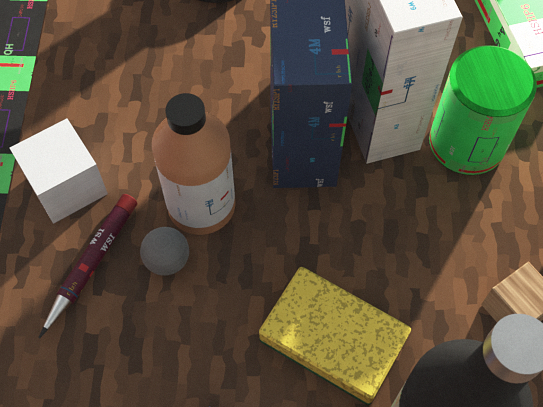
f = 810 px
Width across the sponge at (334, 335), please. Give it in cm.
about 7.4 centimetres
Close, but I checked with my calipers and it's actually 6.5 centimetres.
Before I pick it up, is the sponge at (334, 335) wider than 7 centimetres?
nope
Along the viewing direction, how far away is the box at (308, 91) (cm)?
about 55.2 centimetres
